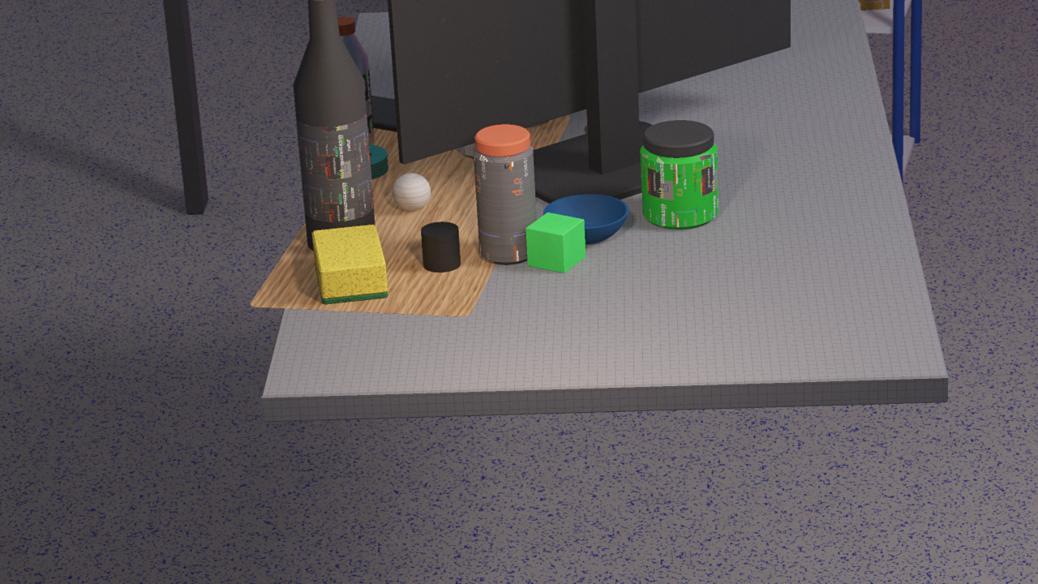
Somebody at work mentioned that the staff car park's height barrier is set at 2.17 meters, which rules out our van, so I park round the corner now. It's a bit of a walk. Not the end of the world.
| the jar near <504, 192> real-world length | 0.15 meters |
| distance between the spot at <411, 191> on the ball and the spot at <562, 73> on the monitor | 0.22 meters |
